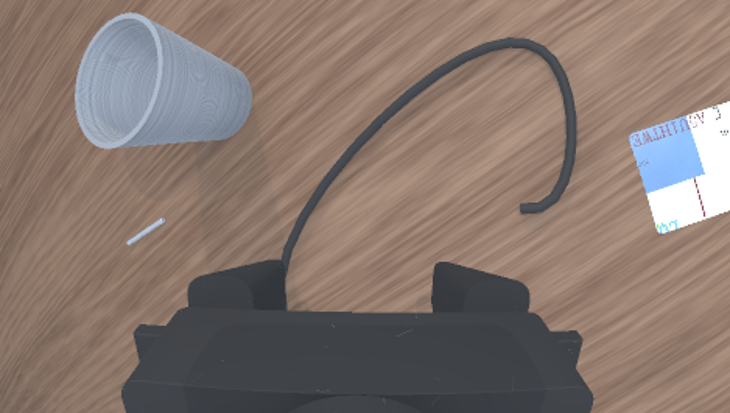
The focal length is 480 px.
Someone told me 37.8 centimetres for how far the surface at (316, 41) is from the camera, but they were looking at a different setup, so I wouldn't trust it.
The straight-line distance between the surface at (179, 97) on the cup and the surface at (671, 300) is 27.5 centimetres.
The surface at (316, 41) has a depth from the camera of 28.1 centimetres.
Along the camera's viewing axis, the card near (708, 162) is 20.5 centimetres out.
